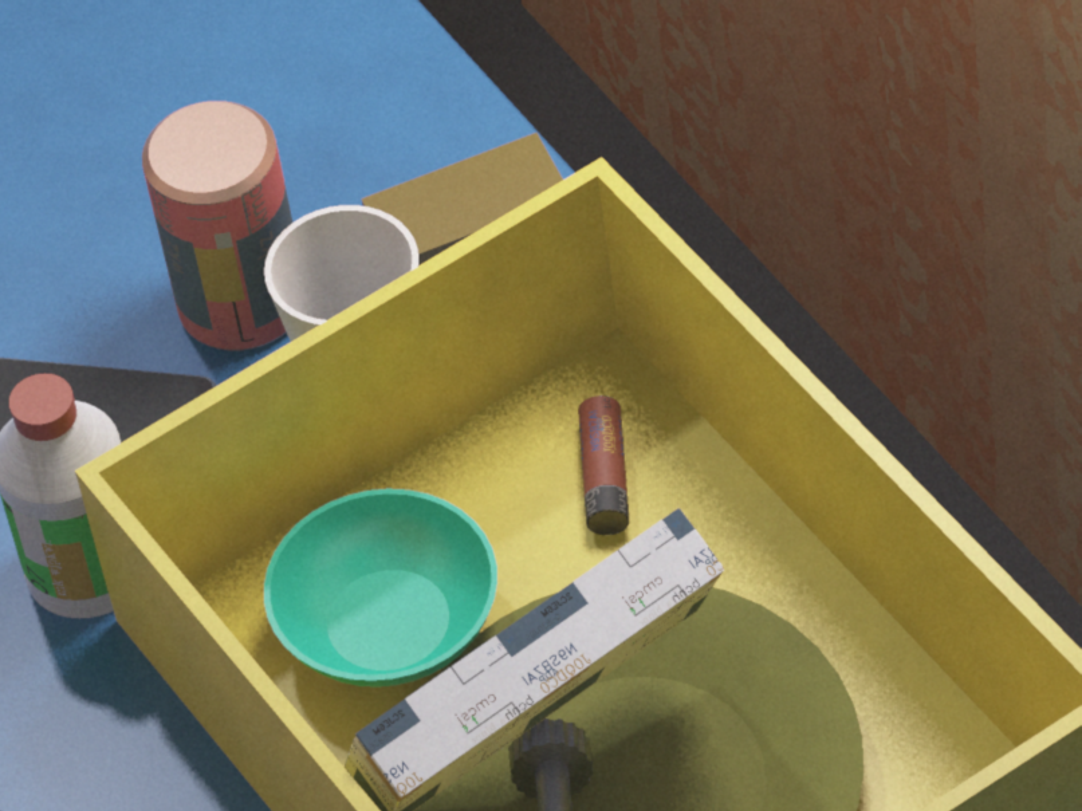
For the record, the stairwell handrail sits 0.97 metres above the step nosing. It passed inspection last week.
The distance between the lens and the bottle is 2.44 metres.
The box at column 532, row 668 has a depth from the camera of 2.3 metres.
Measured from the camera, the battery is 2.5 metres away.
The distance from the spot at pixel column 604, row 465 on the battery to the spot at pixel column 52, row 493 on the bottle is 0.27 metres.
